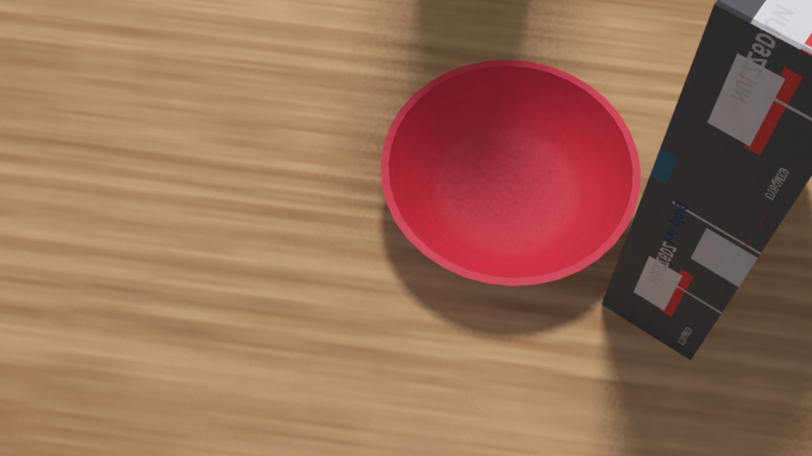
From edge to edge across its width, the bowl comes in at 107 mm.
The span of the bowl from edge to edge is 107 mm.
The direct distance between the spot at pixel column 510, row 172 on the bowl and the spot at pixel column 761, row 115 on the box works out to 185 mm.
